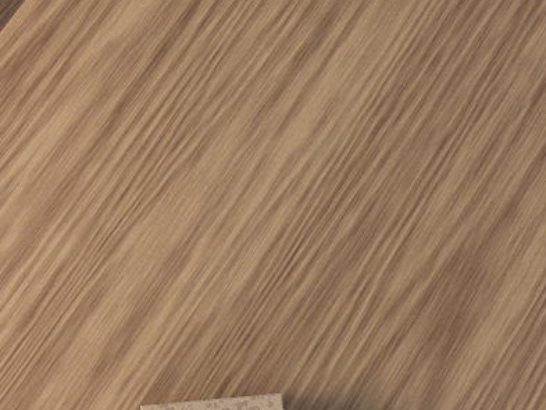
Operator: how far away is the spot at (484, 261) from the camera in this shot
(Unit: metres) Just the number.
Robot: 0.485
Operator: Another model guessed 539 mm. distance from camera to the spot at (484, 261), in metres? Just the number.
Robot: 0.485
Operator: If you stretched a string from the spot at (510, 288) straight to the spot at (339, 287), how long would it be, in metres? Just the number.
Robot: 0.1
